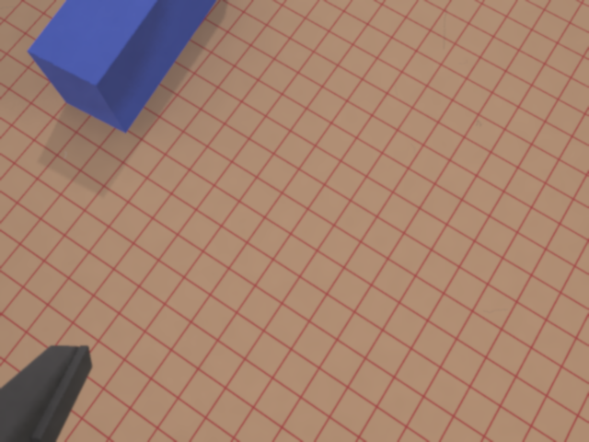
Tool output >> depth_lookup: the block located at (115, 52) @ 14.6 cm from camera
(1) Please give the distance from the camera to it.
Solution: 14.6 cm
